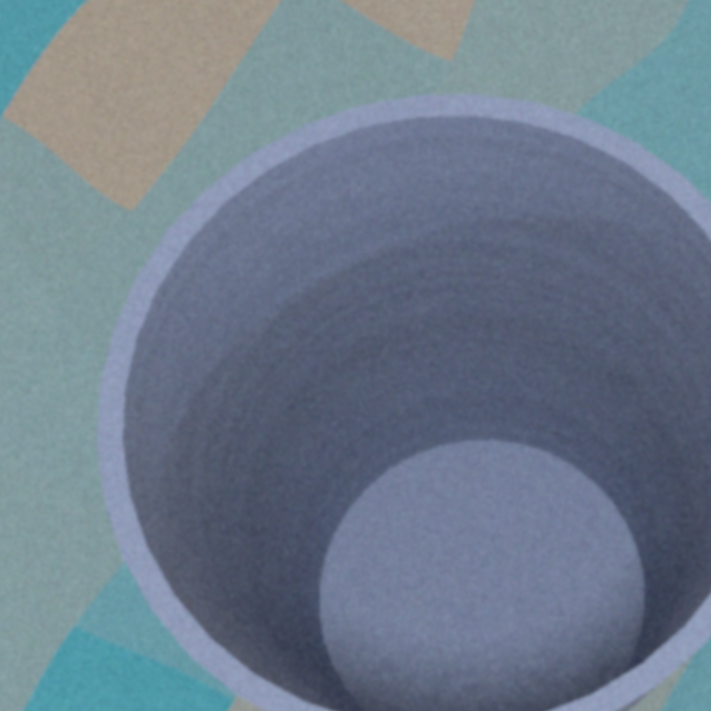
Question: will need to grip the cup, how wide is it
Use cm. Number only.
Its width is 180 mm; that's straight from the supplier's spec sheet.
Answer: 18

